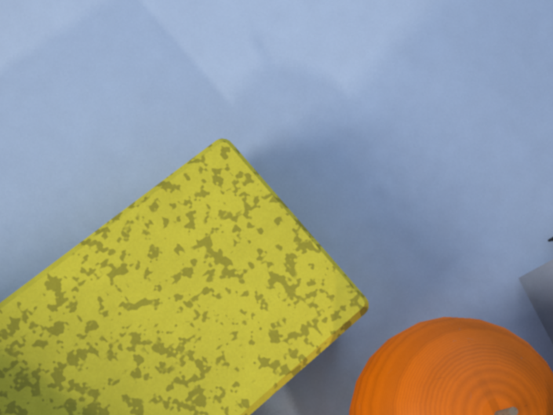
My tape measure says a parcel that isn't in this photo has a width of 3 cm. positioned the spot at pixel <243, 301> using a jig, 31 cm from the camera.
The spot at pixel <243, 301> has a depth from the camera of 31 cm.
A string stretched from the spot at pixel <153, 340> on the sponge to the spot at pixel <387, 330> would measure 9.4 cm.
